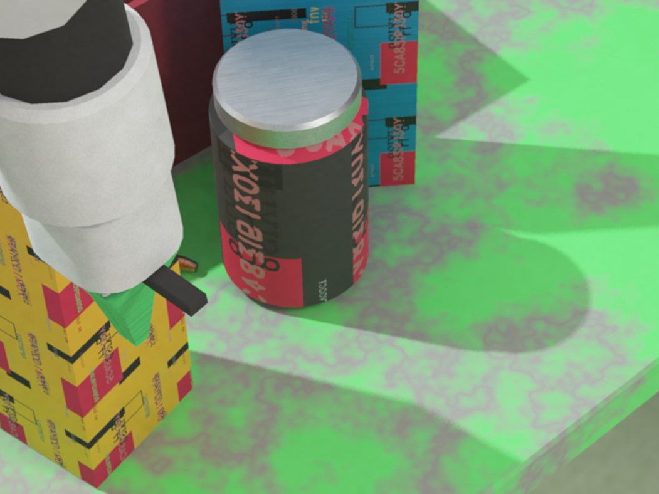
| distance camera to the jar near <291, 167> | 87 centimetres. |
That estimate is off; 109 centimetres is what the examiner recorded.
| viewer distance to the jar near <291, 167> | 109 centimetres. |
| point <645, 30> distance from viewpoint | 136 centimetres. |
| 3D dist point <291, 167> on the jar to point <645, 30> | 39 centimetres. |
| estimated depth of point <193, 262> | 121 centimetres. |
